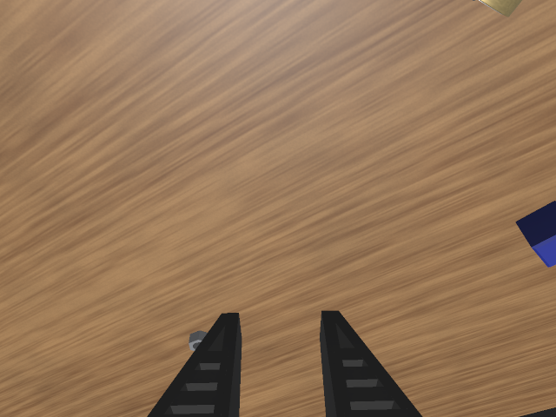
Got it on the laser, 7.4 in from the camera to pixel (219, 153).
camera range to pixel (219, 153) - 7.4 in.
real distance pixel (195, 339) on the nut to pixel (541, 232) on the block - 7.7 in.
